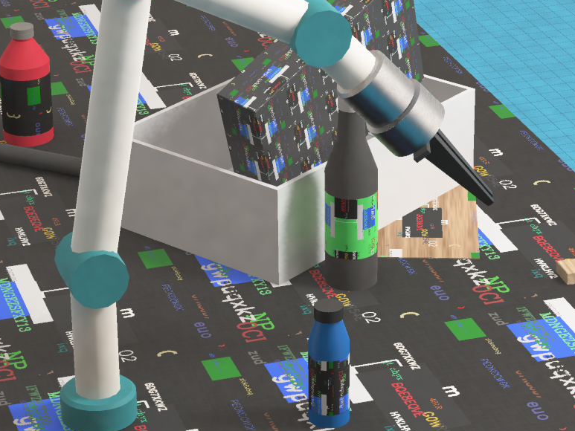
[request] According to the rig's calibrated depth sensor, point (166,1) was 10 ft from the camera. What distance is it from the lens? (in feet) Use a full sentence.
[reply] The distance between the lens and point (166,1) is 10 ft.
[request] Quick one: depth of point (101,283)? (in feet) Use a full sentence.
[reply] The depth of point (101,283) is 6.5 ft.
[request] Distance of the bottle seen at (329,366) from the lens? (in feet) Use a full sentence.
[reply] Seen from the camera, the bottle seen at (329,366) lies at a depth of 6.6 ft.
